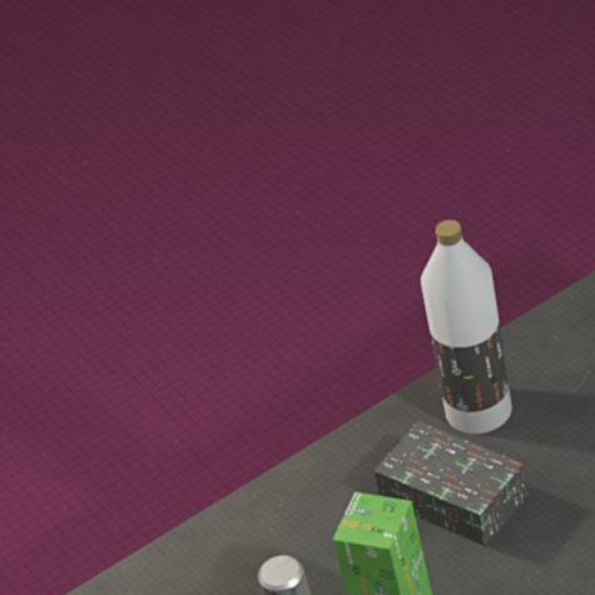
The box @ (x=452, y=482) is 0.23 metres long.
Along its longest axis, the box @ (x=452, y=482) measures 0.23 metres.
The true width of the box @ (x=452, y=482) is 0.15 metres.
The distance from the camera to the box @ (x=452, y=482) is 3.16 metres.
